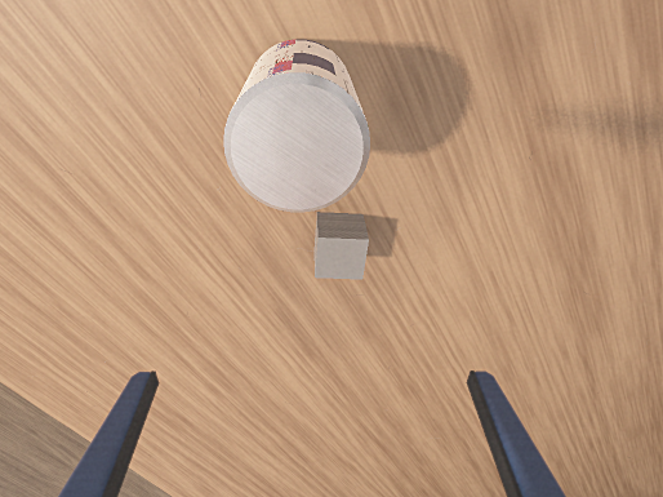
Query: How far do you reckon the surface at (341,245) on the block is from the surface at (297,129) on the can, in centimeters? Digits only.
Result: 14
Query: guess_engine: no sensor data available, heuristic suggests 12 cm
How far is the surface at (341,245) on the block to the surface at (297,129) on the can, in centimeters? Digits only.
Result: 14
